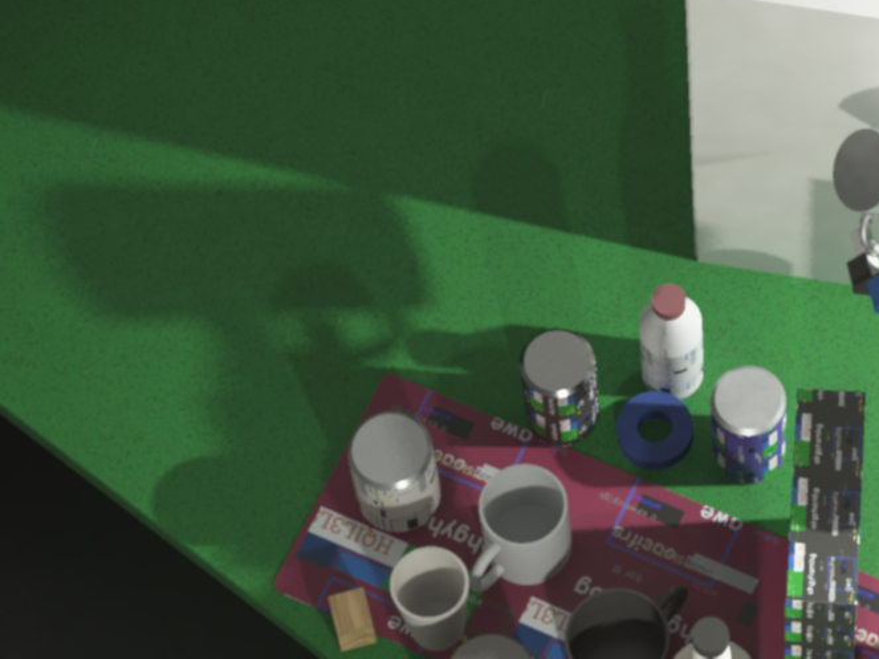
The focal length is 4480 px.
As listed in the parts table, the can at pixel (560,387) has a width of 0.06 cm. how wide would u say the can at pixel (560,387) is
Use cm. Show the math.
0.06 cm can't be right, so I'll go by the picture.
Depth ≈ 393.2 cm
Edge pixels: (523, 391), (596, 383)
Size in pixels = √((596 − 523)² + (391 − 383)²) = 73 px
Physical size = depth × size in pixels ÷ focal length = 393.2 × 73 ÷ 4480 = 6.4 cm
